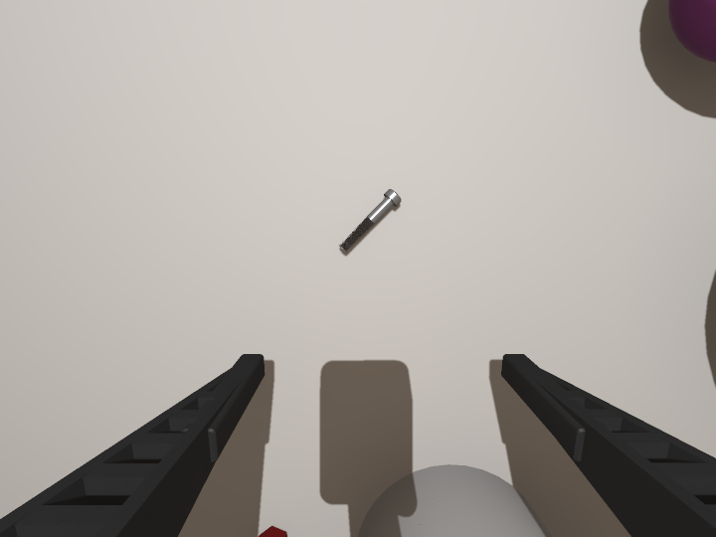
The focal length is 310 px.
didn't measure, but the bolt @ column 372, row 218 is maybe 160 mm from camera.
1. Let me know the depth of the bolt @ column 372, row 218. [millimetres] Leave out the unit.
134
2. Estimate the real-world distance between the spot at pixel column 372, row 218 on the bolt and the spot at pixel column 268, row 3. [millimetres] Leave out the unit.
108
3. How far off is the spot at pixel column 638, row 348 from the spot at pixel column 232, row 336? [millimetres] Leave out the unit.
182
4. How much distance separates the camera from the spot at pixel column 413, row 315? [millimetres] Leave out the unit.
140
